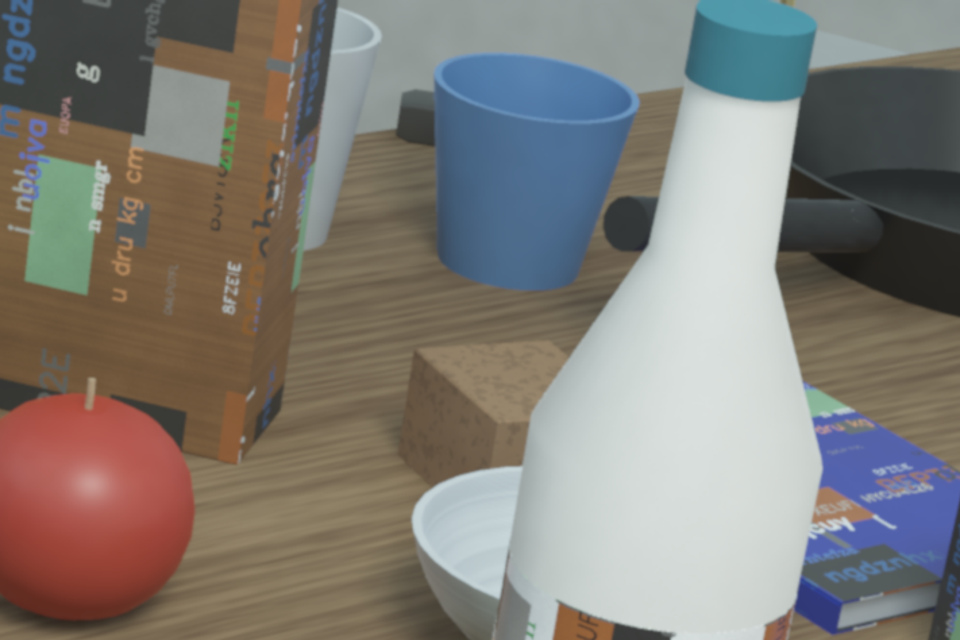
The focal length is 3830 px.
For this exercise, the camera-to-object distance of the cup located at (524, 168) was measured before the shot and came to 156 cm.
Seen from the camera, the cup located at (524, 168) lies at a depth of 156 cm.
